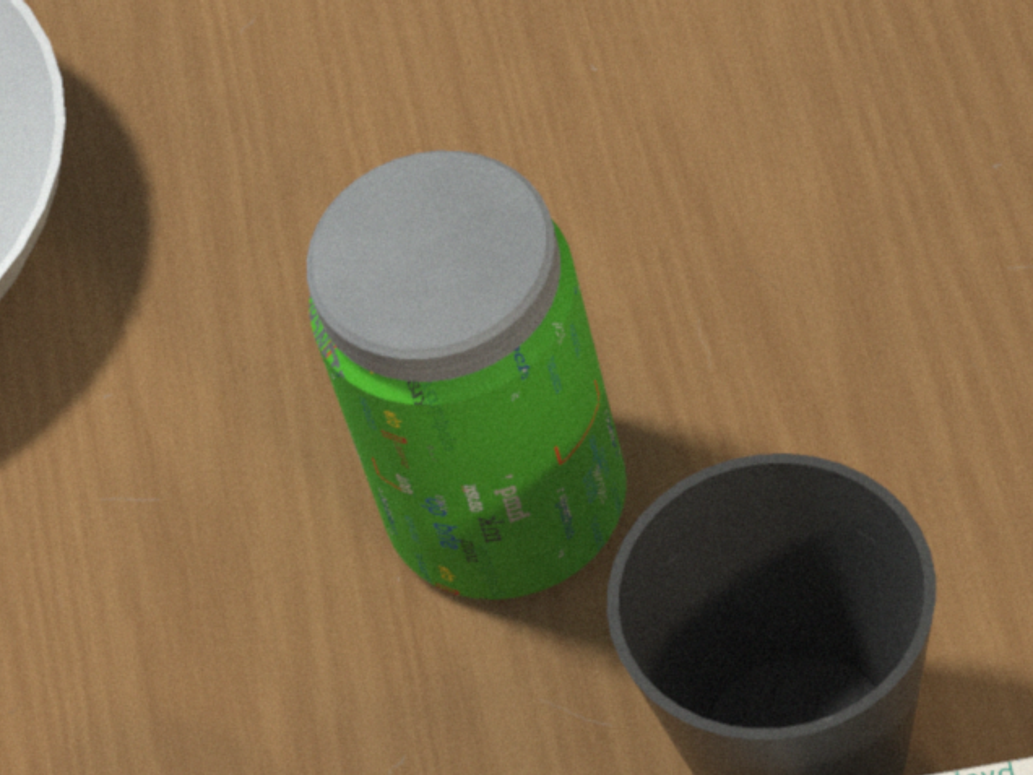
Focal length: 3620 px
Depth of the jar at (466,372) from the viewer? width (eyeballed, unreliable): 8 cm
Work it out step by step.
Actual size ≈ 7.2 cm
Edge pixels: (340, 406), (594, 343)
Apparent size = √((594 − 340)² + (406 − 343)²) = 262 px
Depth = focal length × actual size / apparent size = 3620 × 7.2 / 262 = 99.5 cm
